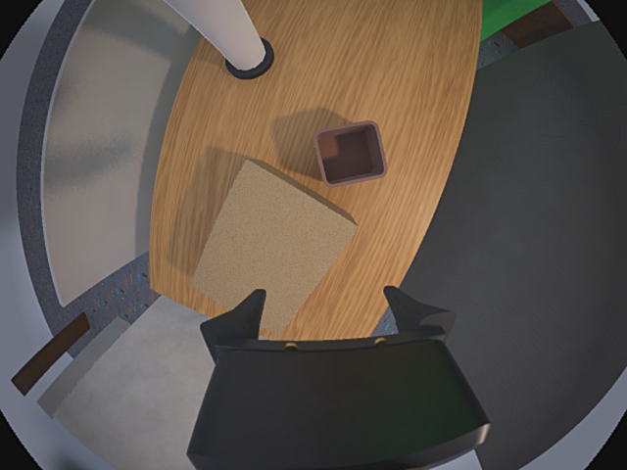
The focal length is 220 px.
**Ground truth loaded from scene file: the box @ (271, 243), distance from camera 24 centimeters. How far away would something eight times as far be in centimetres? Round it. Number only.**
192

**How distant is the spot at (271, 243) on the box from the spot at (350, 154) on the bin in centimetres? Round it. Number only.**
15

